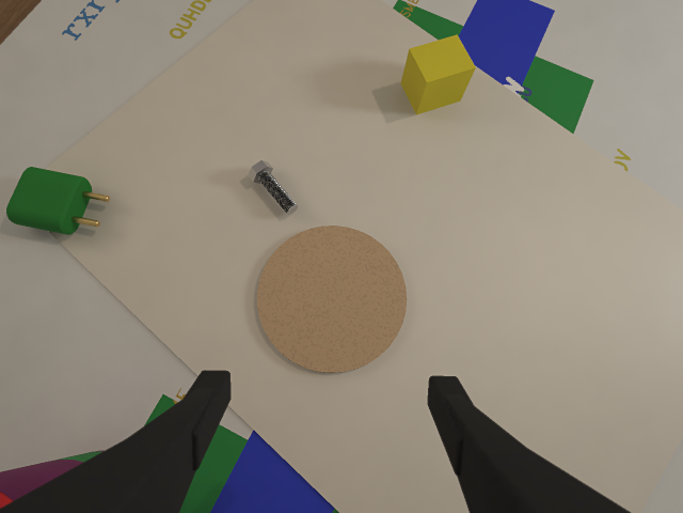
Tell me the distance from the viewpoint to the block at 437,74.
Approximately 0.322 metres
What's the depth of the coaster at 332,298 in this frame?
Approximately 0.304 metres
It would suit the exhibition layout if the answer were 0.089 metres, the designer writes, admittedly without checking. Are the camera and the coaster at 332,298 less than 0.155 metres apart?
No
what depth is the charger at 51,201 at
Approximately 0.299 metres
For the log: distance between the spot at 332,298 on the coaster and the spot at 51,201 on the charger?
Approximately 0.197 metres
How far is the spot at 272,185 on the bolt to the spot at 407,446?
Approximately 0.194 metres
